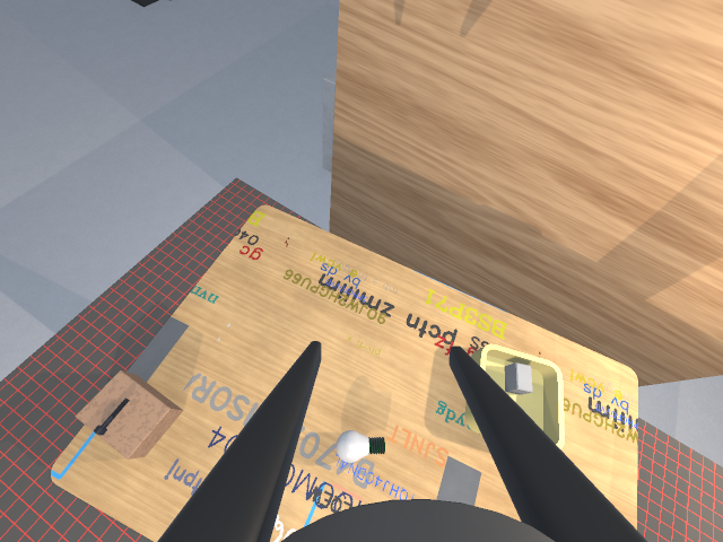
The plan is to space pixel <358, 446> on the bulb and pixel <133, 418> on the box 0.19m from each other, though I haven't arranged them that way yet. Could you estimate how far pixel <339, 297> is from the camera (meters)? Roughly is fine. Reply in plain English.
Maybe 0.42m.
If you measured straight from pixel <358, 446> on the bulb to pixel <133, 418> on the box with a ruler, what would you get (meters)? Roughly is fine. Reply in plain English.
Estimated: 0.22m.
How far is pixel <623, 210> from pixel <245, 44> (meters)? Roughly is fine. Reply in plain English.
roughly 2.32m
